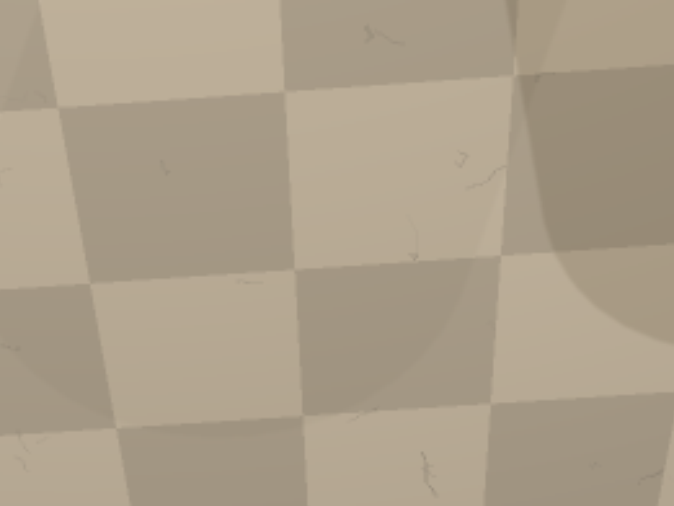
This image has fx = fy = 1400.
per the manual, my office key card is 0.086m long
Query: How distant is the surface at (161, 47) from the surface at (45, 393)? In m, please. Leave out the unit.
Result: 0.091
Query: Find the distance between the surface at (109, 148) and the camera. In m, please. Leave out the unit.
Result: 0.268
